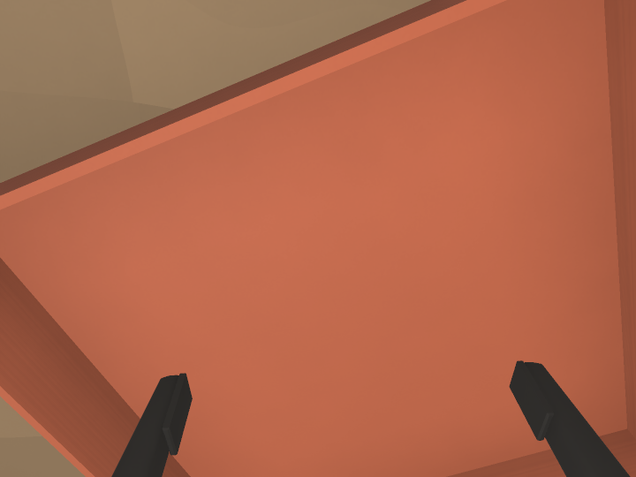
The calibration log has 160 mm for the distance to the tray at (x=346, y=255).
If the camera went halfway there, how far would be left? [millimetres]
80

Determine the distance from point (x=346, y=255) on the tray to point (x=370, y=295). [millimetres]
21

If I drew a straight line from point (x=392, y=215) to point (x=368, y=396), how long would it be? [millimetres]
91

